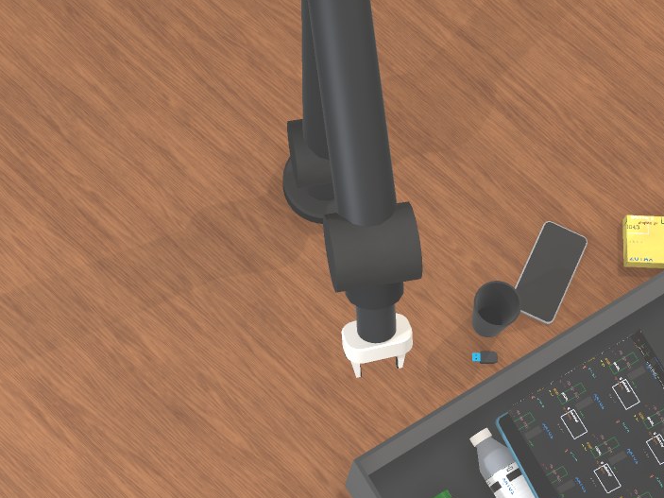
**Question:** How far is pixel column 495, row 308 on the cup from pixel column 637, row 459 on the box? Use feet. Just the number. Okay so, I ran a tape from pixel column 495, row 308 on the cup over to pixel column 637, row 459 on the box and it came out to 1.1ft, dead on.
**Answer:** 1.1

